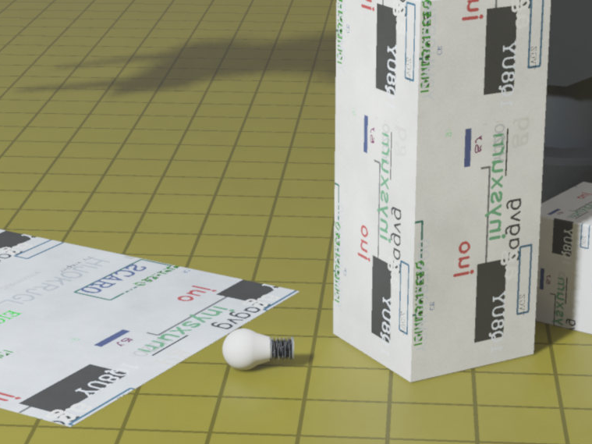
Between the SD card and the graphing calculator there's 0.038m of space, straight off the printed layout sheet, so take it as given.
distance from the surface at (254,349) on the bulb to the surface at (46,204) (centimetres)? 31.5 cm
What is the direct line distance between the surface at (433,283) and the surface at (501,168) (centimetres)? 6.5 cm
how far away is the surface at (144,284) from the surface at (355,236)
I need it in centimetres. 16 cm
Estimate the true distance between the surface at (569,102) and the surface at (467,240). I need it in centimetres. 30.4 cm
